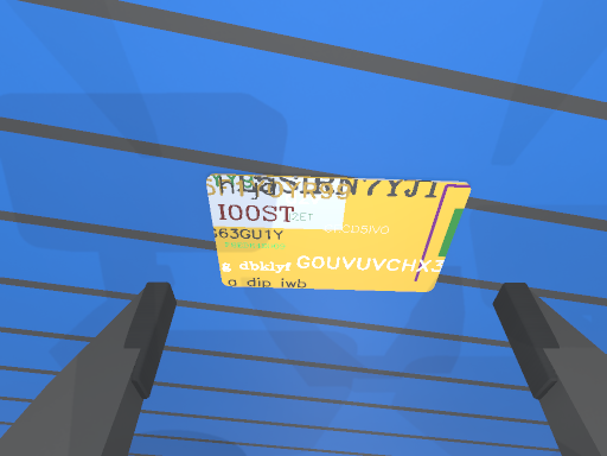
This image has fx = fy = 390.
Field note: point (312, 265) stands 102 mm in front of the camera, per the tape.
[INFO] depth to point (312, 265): 102 mm.
